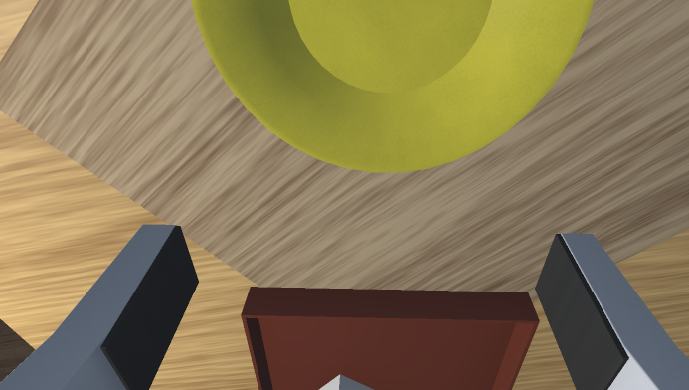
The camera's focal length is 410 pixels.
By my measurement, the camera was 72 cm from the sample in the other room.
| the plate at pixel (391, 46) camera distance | 17 cm. |
